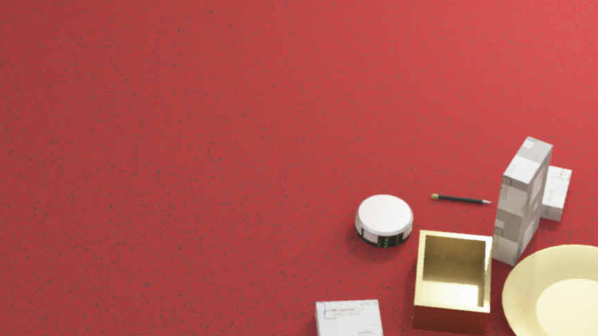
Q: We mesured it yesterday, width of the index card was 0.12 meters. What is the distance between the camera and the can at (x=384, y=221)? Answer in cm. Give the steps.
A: Real size ≈ 8.4 cm
Opposite edges: (355, 221), (412, 221)
Apparent size = 412 - 355 = 57 px
Focal length ≈ 1570 px
Depth = focal length × real size / apparent size = 1570 × 8.4 / 57 = 231.4 cm
